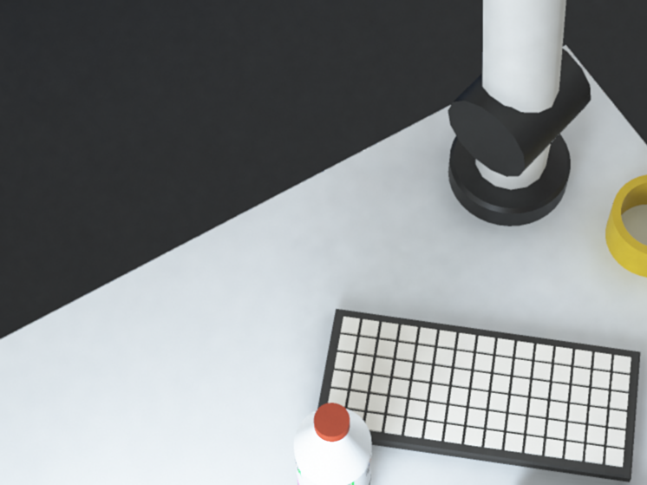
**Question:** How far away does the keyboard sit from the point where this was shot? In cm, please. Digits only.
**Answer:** 144

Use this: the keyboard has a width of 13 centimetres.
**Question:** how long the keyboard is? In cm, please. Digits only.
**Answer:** 30

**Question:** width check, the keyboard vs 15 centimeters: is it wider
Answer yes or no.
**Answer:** no

